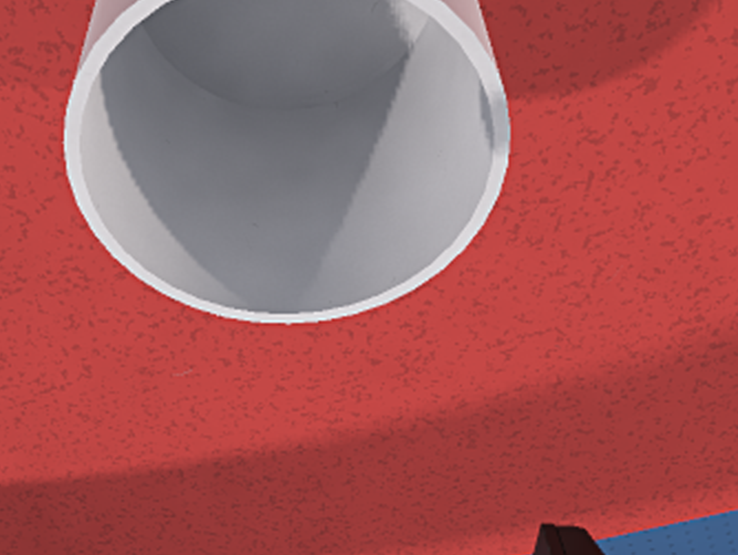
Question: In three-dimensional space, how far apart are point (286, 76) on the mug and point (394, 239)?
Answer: approx. 2.8in

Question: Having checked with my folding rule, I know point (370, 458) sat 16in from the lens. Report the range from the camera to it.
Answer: 16in

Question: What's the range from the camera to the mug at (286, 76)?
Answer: approx. 10.7in

